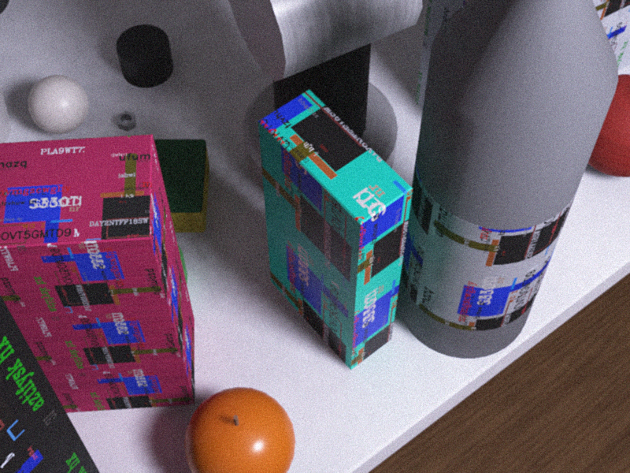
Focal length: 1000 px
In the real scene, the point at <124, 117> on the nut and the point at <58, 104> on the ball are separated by 5.5 cm, point to point.
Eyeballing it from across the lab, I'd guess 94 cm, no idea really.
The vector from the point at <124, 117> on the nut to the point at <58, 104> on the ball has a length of 5.5 cm.
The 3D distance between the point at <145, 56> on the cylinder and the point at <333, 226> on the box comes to 29 cm.
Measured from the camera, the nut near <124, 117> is 74.5 cm away.
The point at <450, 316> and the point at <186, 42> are 33.1 cm apart.
